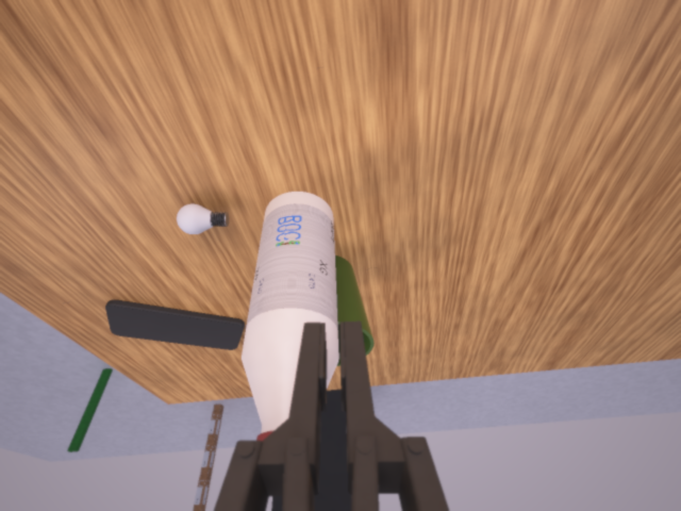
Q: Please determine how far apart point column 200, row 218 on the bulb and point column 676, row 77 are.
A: approx 33.4 centimetres
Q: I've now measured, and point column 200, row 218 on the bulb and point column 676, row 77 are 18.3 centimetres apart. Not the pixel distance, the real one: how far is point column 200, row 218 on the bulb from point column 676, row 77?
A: The answer is 18.3 centimetres.
